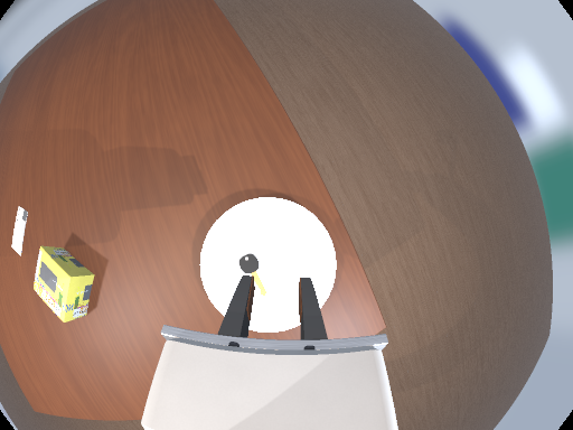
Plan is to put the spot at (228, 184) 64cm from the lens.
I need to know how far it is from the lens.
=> About 25cm.
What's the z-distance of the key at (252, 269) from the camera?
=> About 23cm.
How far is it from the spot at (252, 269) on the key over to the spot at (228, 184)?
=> About 10cm.
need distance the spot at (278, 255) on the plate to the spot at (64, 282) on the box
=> About 28cm.
